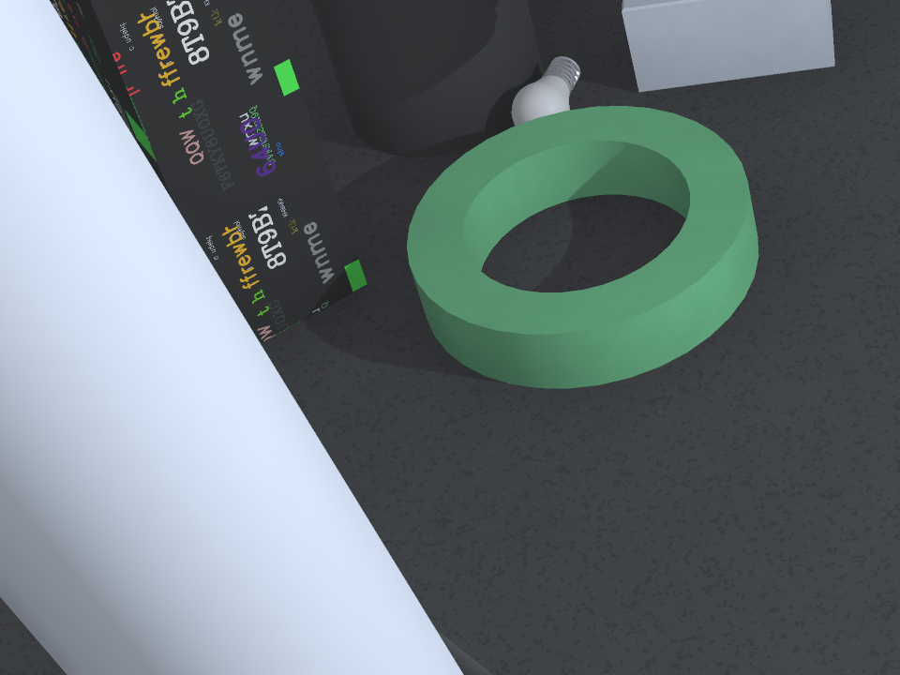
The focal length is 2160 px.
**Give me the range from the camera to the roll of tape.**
About 668 mm.

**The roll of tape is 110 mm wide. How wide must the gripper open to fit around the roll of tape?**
110 mm.

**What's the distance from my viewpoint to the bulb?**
About 765 mm.

